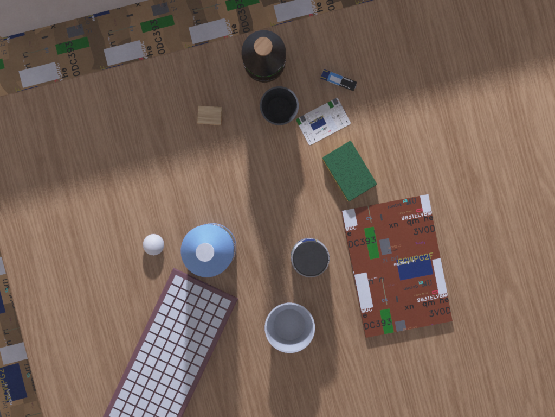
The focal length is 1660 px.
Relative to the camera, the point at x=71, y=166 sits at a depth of 3.03 m.
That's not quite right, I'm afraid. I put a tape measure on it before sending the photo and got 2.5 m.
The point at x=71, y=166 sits 2.5 m from the camera.
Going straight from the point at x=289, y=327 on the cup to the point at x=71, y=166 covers 0.41 m.
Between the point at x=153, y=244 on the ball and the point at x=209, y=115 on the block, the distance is 0.21 m.
